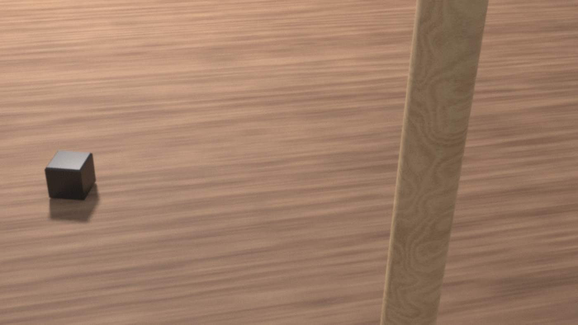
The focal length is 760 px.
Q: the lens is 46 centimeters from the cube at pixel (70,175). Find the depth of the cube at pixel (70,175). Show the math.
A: Distance from the camera = 46.0 cm, as given
No estimate is needed, so the answer is 46.0 cm.
